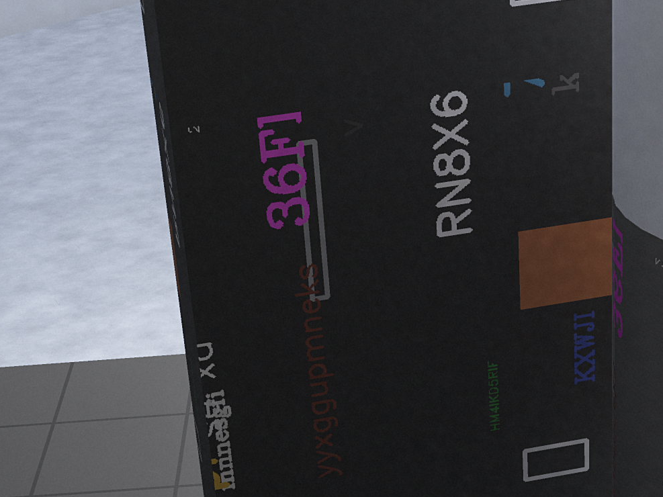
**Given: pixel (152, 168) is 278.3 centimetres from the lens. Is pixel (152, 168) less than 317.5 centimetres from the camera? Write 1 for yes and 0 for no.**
1

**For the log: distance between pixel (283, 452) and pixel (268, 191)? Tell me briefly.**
Straight line: 8.1 centimetres.

